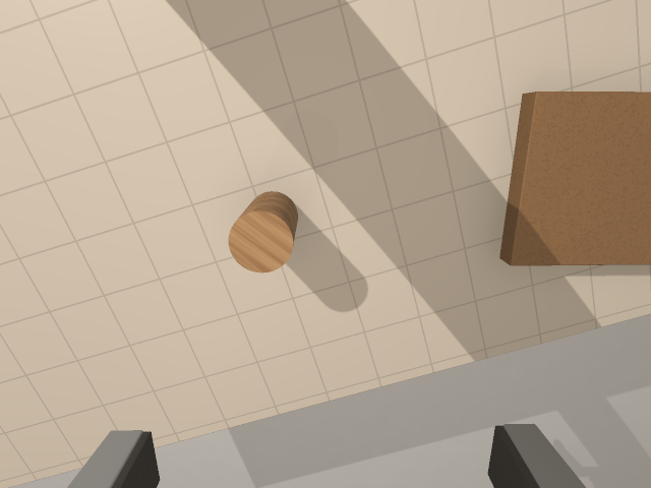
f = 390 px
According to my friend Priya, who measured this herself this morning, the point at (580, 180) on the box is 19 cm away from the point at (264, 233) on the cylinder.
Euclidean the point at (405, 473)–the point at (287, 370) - 120.7 cm.
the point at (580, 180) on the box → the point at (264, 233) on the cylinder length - 19 cm.
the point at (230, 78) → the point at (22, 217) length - 15.9 cm.
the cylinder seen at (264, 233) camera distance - 19.2 cm.
